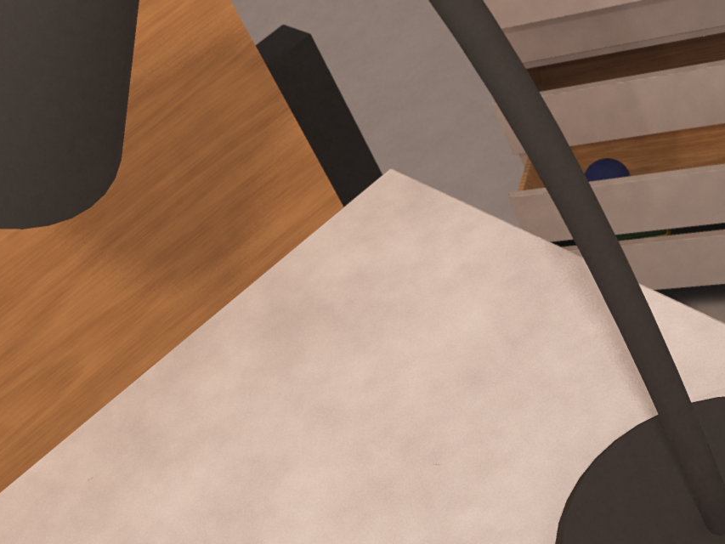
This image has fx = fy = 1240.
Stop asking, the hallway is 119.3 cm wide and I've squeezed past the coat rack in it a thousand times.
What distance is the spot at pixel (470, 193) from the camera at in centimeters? about 213.1 cm
